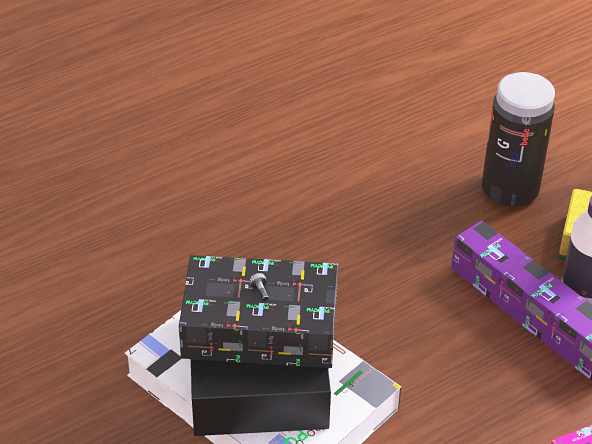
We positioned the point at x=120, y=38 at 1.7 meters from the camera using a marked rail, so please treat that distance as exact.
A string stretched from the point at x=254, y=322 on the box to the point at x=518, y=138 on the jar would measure 0.37 meters.
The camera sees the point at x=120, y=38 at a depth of 1.7 meters.
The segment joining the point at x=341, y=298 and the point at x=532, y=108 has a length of 0.26 meters.
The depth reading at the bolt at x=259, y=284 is 1.23 meters.
